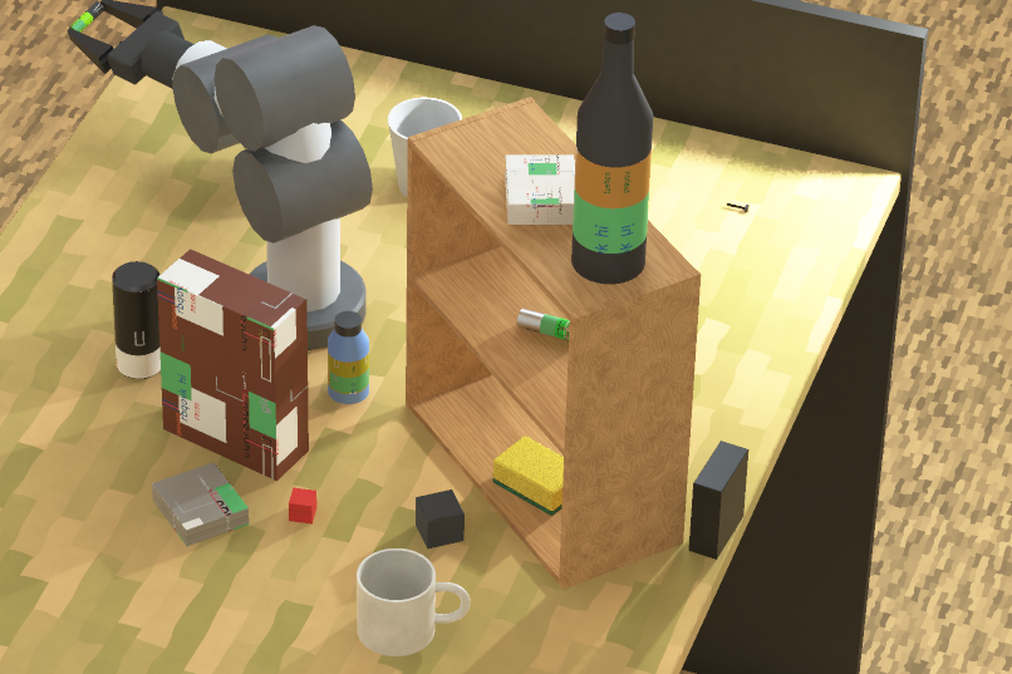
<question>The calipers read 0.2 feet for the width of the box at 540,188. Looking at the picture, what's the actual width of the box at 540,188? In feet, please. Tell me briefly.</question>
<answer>0.2 feet wide.</answer>
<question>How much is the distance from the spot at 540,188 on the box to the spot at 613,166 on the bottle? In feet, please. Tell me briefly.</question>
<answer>0.5 feet</answer>
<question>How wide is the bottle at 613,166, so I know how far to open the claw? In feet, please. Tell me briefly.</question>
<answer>0.2 feet wide.</answer>
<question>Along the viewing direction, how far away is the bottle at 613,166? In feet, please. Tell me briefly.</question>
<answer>That's 12.1 feet.</answer>
